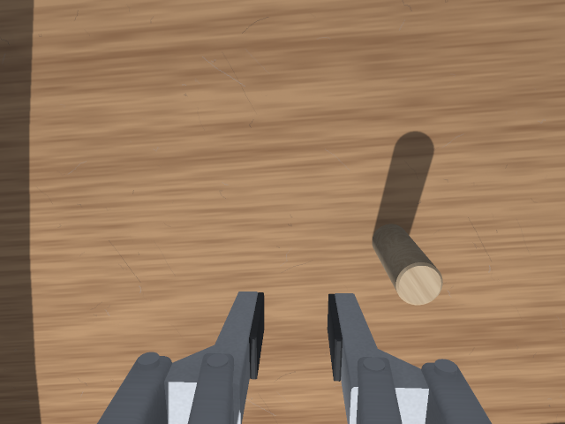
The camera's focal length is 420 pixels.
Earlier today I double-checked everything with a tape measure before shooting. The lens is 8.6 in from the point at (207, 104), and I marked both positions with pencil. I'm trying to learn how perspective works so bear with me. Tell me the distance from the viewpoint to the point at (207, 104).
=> 8.6 in
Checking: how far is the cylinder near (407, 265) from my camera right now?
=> around 7 in
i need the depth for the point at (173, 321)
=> around 9.9 in
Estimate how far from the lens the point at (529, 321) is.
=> around 9.7 in
